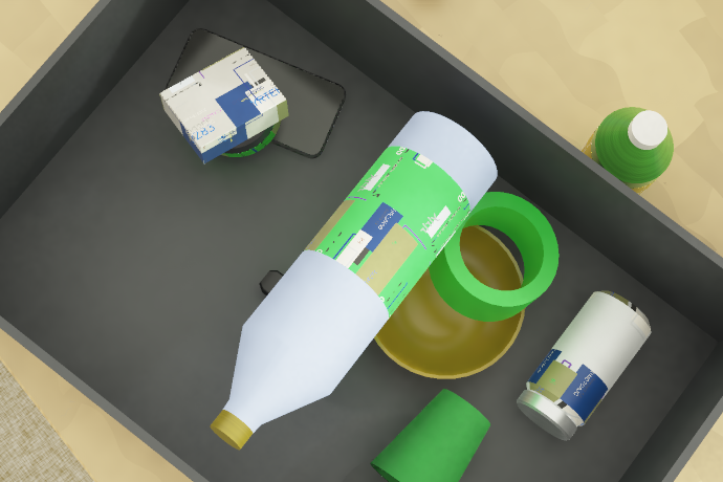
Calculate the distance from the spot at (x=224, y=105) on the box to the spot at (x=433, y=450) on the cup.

about 34.4 centimetres

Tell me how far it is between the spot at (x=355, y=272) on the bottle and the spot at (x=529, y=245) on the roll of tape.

about 21 centimetres

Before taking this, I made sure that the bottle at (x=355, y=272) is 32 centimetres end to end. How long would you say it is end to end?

32 centimetres

